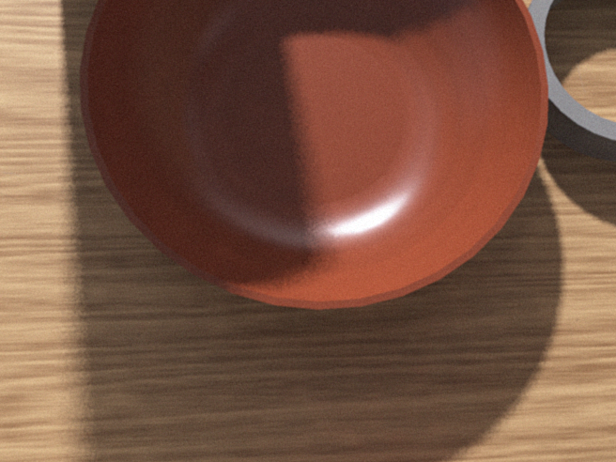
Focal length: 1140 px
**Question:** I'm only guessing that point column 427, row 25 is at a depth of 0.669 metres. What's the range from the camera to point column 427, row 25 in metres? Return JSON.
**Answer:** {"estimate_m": 0.491}

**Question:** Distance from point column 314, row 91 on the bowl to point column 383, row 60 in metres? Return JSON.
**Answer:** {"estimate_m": 0.034}

